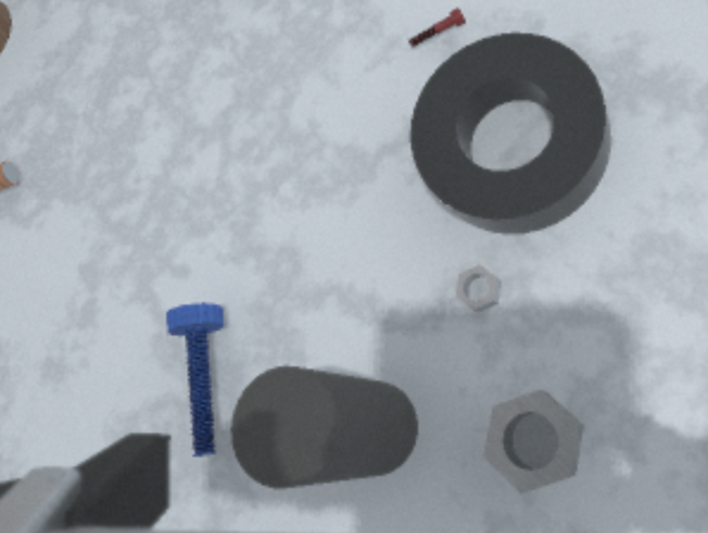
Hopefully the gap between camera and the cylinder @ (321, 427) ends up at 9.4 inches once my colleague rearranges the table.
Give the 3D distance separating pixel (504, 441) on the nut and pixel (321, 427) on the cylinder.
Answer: About 2.5 inches
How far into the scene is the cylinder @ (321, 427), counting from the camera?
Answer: About 7.6 inches
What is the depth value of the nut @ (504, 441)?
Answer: About 8.9 inches
